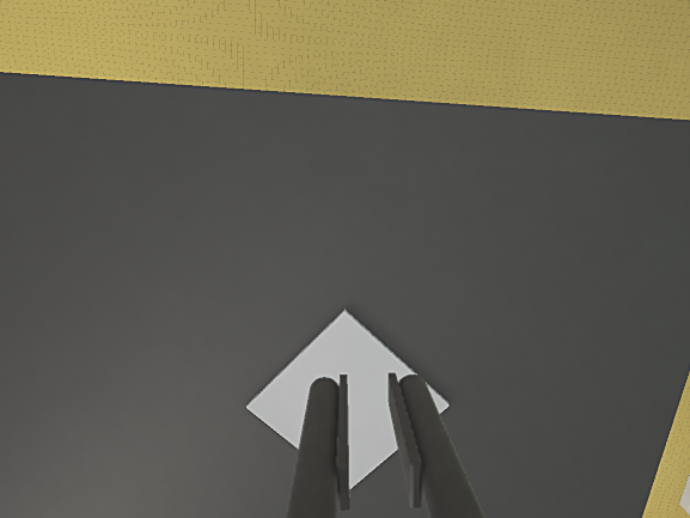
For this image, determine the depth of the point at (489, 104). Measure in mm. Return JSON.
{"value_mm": 1034}
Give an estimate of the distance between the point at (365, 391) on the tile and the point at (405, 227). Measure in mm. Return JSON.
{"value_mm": 125}
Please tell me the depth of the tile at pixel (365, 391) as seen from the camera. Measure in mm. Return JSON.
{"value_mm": 266}
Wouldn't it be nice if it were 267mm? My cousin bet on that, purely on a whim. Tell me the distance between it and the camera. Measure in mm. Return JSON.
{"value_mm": 266}
